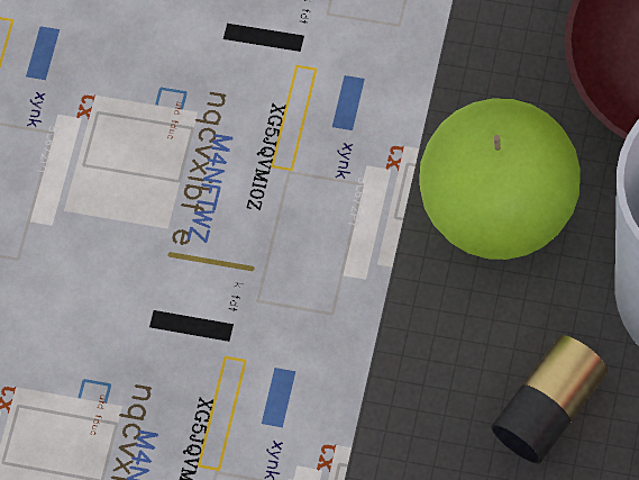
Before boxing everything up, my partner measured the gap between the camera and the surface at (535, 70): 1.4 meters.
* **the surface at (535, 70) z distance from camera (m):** 1.4
